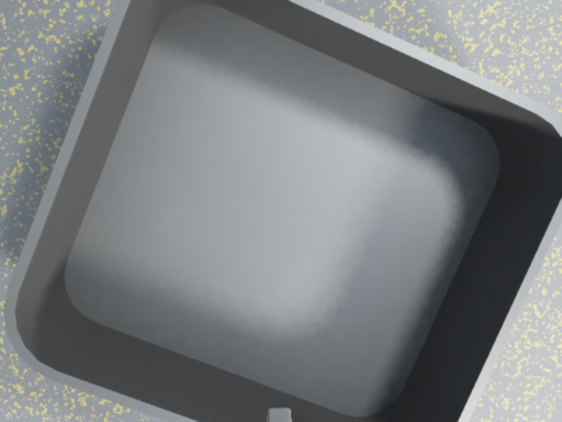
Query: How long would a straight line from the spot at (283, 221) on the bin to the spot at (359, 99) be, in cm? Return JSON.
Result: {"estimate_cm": 8}
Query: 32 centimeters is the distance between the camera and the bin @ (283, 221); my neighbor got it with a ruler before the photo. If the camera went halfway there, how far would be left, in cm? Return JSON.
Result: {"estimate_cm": 16}
